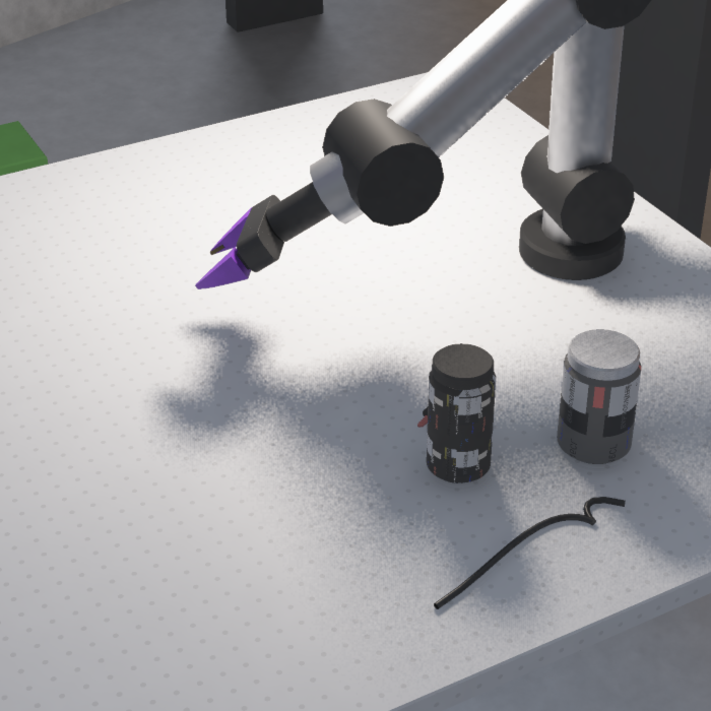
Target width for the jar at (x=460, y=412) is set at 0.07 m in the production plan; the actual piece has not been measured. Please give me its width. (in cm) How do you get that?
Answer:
Depth: about 152.3 cm
Edge pixels: (427, 412), (492, 414)
Size in the image = sqrt((492 - 427)^2 + (414 - 412)^2) = 65 px
Focal length: about 1520 px
Actual size = depth * size in the image / focal length = 152.3 * 65 / 1520 = 6.5 cm
